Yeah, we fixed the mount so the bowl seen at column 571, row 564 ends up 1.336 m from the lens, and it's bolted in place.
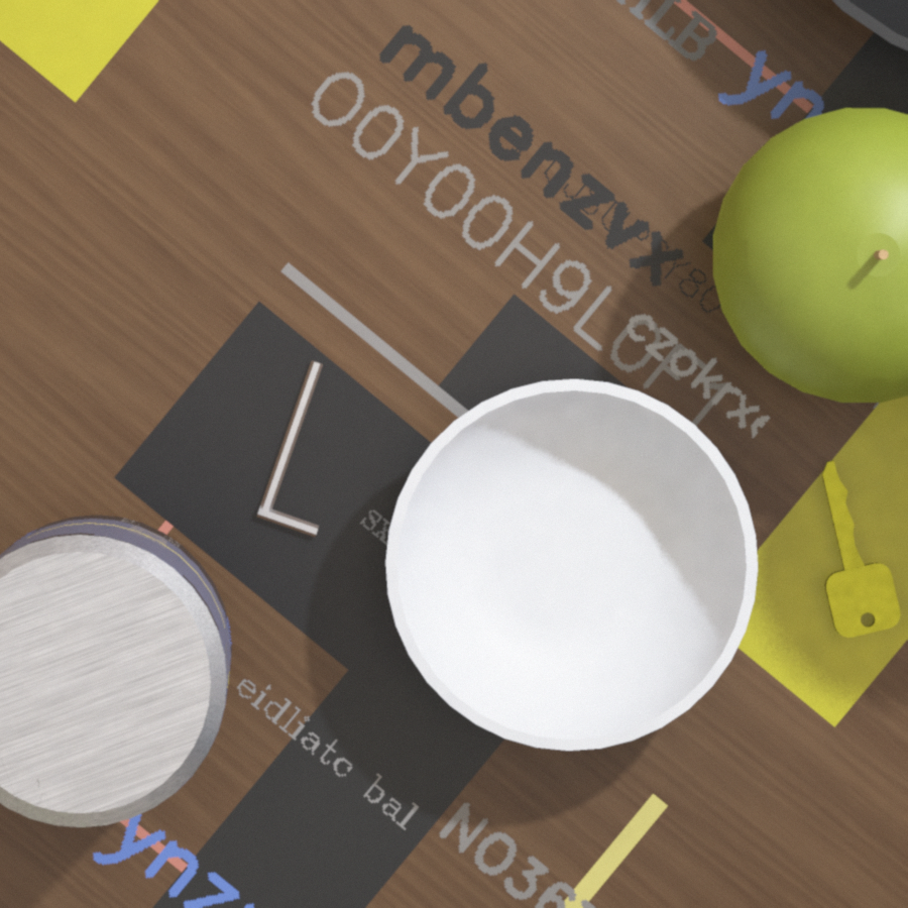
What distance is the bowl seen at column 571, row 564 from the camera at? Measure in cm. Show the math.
Distance from the camera ≈ 133.6 cm, as given
So the depth is 133.6 cm.
